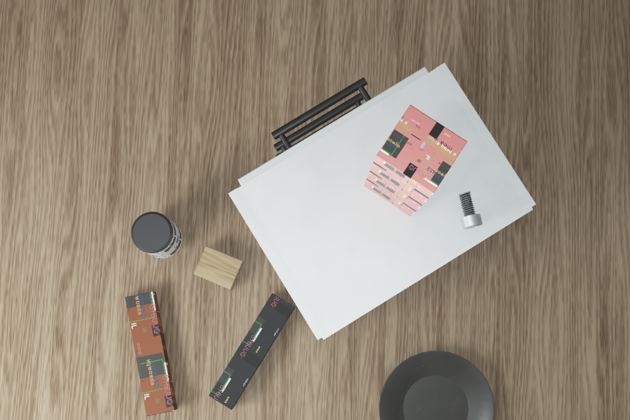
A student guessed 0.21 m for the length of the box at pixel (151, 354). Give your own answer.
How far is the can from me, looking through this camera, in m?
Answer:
1.49
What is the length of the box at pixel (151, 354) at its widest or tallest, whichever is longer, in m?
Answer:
0.2
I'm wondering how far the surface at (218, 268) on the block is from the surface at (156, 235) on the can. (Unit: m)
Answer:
0.13
